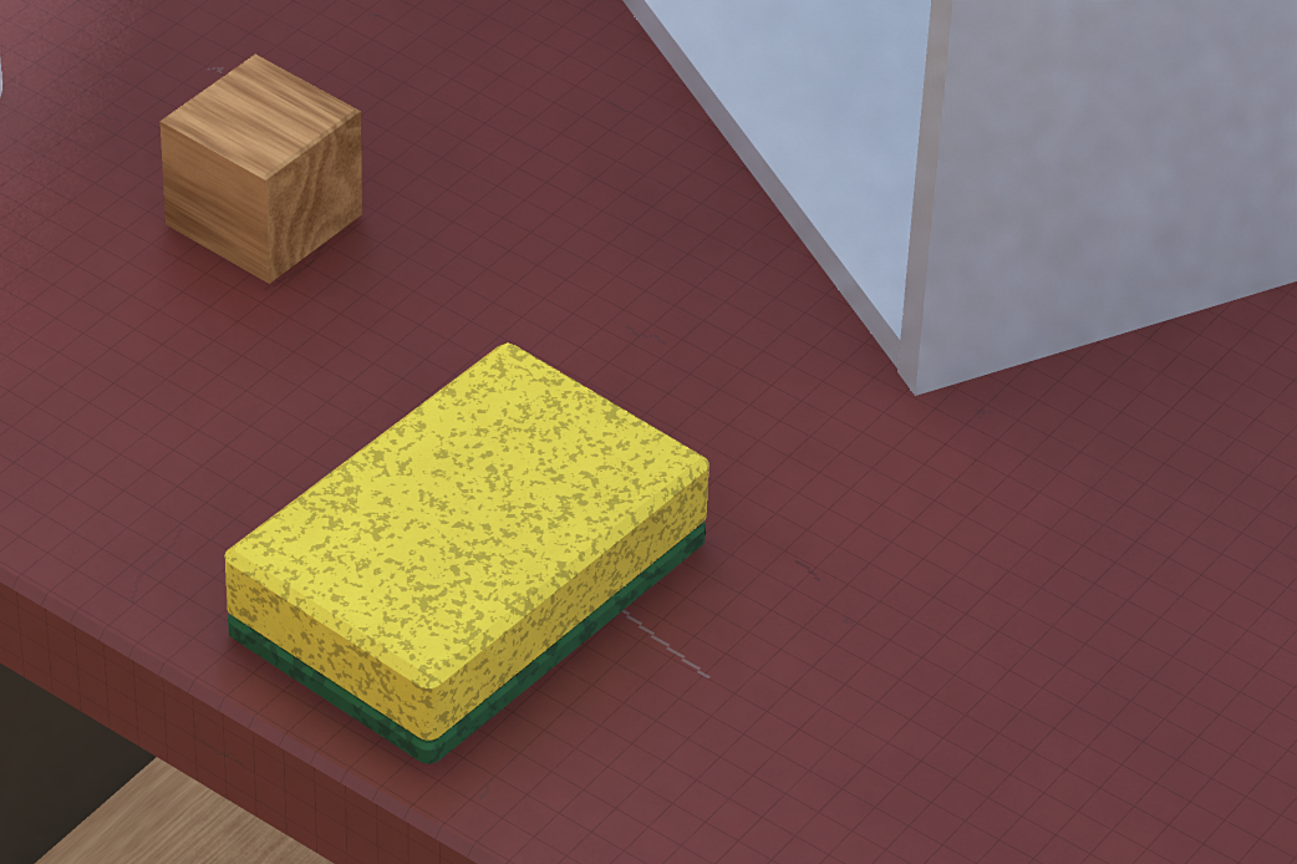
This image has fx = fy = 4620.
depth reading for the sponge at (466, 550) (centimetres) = 94.6
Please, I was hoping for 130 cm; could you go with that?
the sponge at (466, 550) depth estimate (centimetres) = 94.6
